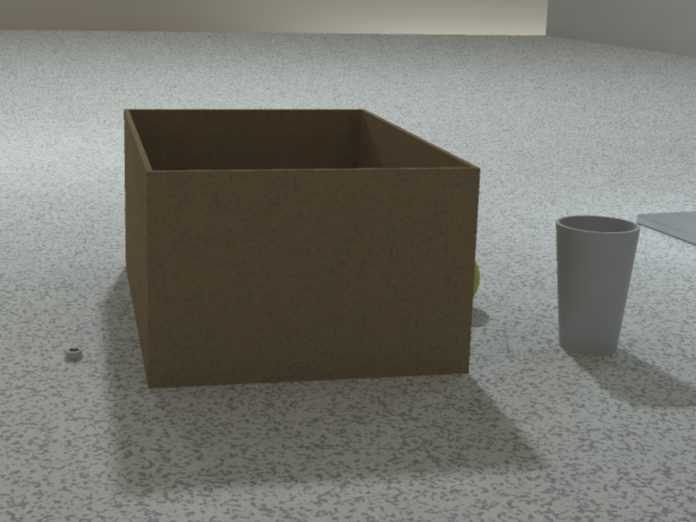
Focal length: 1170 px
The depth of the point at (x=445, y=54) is 4489 mm.
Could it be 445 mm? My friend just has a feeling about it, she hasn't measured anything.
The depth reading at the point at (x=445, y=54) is 4489 mm.
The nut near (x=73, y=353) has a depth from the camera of 959 mm.
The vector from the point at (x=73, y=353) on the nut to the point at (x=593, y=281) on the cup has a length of 438 mm.
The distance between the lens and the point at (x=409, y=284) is 931 mm.
